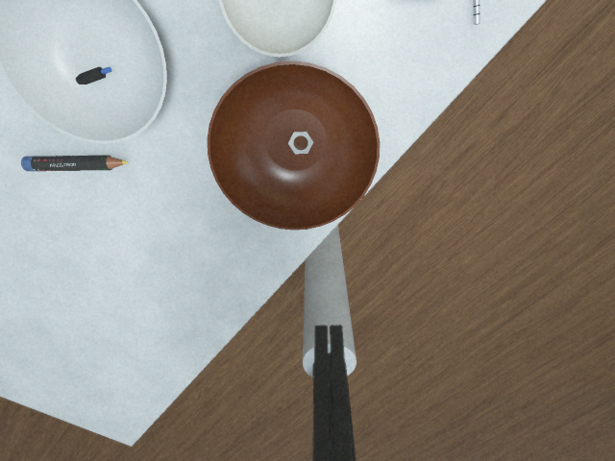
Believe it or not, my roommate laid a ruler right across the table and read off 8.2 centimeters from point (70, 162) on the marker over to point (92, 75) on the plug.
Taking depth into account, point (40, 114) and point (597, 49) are 103.5 centimeters apart.
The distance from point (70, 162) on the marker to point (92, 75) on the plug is 8.2 centimeters.
